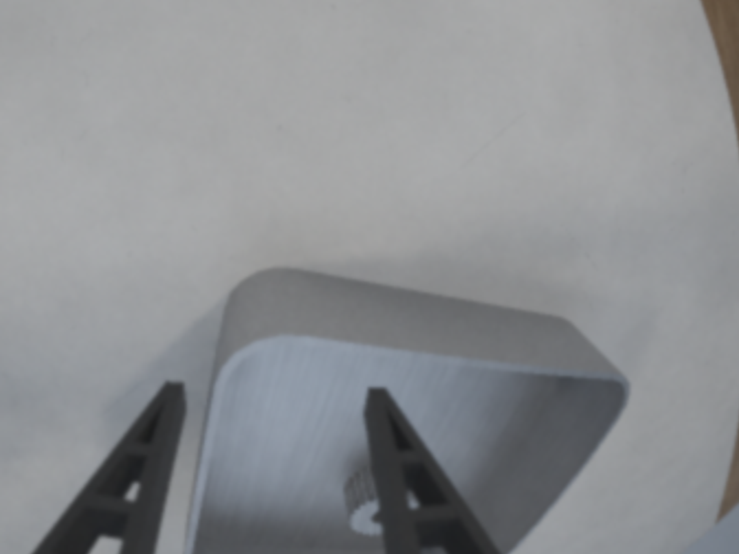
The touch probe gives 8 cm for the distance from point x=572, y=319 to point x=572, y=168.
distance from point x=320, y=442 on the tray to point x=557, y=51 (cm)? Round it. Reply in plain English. Straight line: 21 cm.
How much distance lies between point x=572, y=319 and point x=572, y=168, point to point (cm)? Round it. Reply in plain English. No need to estimate: it's 8 cm.
